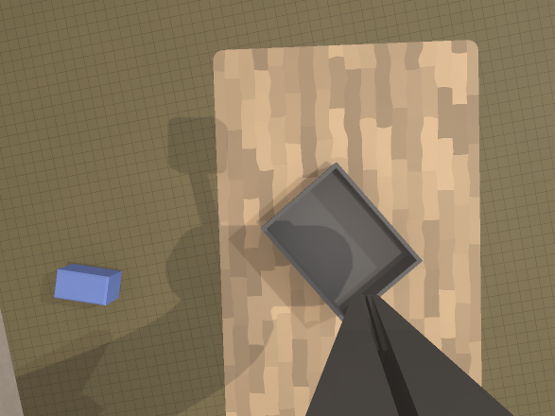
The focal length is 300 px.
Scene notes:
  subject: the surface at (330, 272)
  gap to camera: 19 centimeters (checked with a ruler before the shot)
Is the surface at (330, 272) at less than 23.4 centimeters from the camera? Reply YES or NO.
YES
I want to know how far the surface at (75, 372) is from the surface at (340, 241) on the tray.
19.6 centimeters
